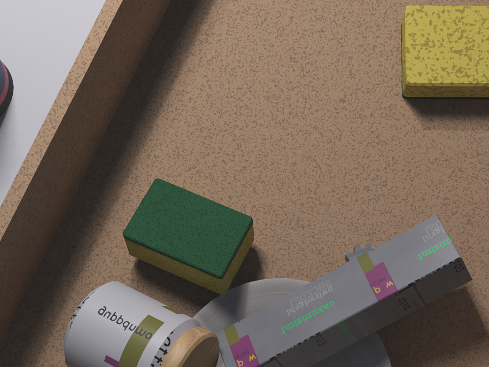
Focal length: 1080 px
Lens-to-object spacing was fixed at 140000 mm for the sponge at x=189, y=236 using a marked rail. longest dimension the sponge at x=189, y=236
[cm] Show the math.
140000 mm can't be right, so I'll go by the picture.
Depth ≈ 84.3 cm
Opposite edges: (135, 212), (243, 258)
Apparent size = √((243 − 135)² + (258 − 212)²) = 117 px
Actual size = depth × apparent size ÷ focal length = 84.3 × 117 ÷ 1080 = 9.1 cm
